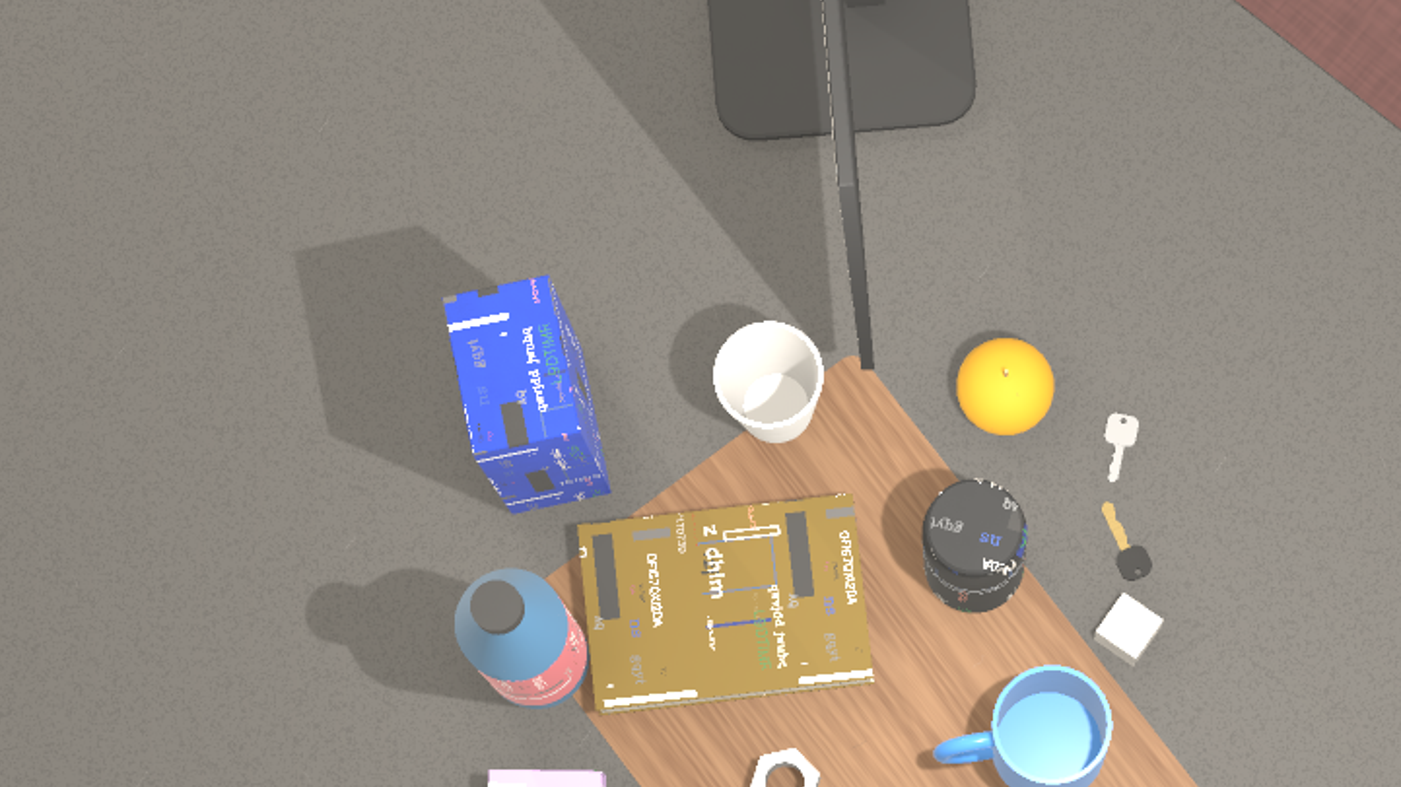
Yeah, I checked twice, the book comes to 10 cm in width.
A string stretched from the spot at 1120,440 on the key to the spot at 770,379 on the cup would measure 19 cm.
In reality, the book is 10 cm wide.
